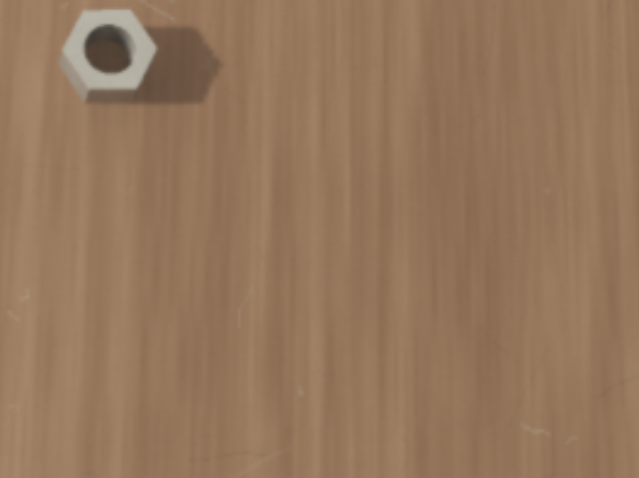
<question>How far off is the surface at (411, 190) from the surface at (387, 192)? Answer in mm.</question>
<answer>Approx. 6 millimeters</answer>
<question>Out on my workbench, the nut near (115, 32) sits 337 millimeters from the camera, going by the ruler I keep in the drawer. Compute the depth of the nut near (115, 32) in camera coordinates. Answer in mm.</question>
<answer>337 millimeters</answer>
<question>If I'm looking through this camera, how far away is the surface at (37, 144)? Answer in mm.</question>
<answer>Approx. 332 millimeters</answer>
